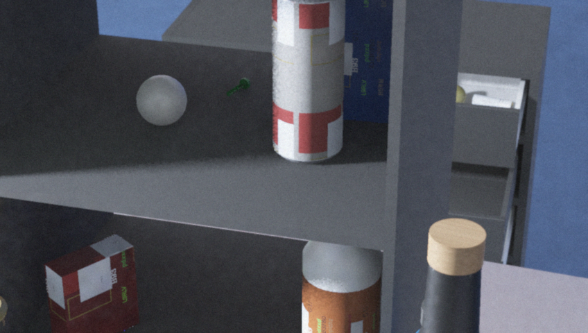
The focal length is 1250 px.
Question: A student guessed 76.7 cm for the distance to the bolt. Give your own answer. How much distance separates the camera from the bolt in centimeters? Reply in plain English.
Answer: Estimated at 105.1 cm.

